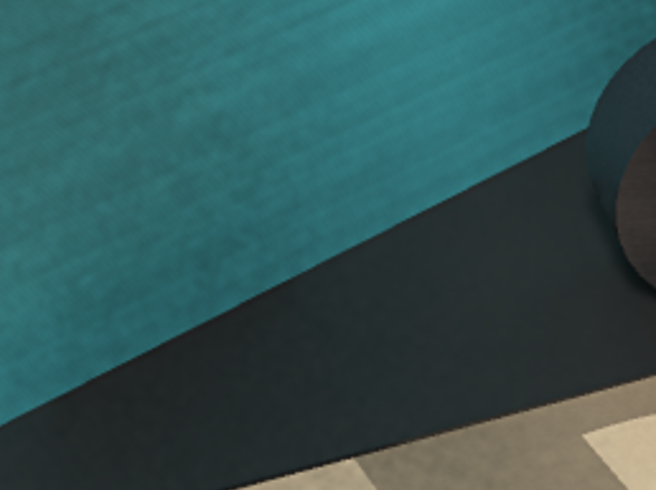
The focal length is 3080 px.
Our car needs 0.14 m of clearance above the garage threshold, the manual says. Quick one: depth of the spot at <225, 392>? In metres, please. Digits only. 0.41
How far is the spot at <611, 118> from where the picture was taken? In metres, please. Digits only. 0.42
